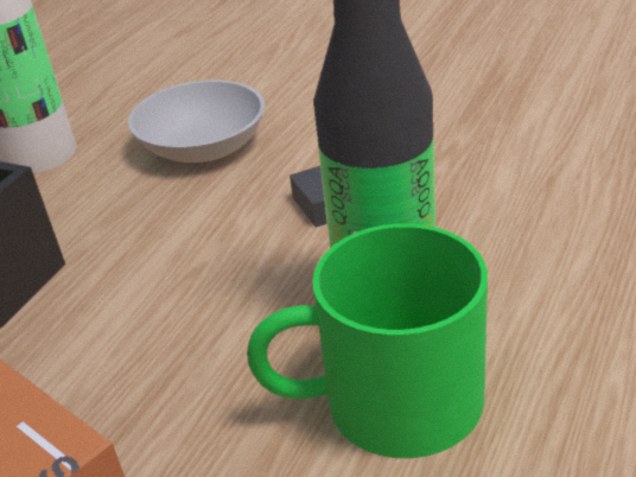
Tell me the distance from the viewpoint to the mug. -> 40.5 cm
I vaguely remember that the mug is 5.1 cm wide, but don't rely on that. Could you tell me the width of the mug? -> 10.2 cm
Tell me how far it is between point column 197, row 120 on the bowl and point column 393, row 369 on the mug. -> 38 cm
